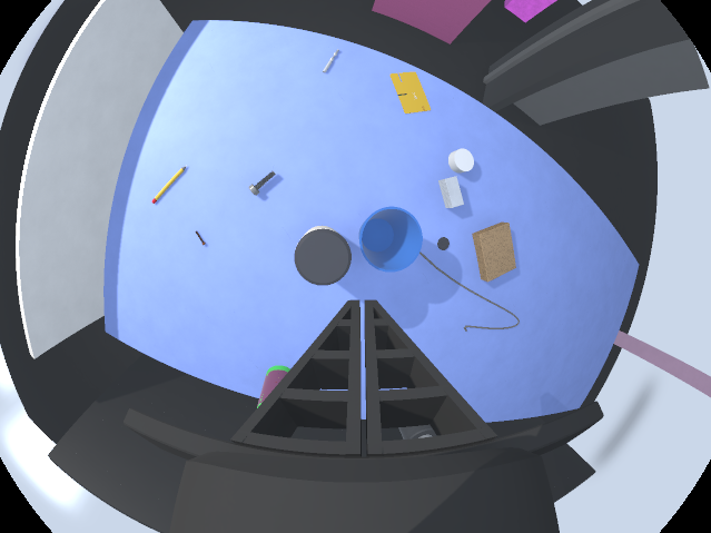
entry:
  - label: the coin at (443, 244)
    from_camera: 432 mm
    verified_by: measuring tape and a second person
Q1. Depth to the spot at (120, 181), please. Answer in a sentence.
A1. That's 317 mm.

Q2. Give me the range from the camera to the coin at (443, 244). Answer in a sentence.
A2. The depth is 432 mm.

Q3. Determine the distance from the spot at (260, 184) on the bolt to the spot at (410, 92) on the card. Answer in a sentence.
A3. It comes to 307 mm.

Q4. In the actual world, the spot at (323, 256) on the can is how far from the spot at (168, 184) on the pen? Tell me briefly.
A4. 319 mm

